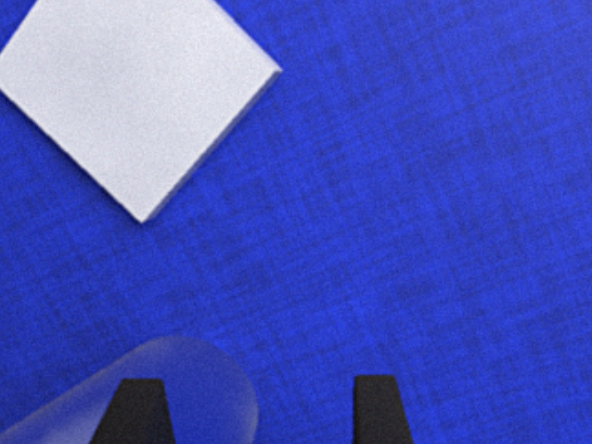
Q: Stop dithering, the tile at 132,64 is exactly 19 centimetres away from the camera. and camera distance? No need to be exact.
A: 19 centimetres
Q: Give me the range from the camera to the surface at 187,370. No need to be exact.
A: 19 centimetres
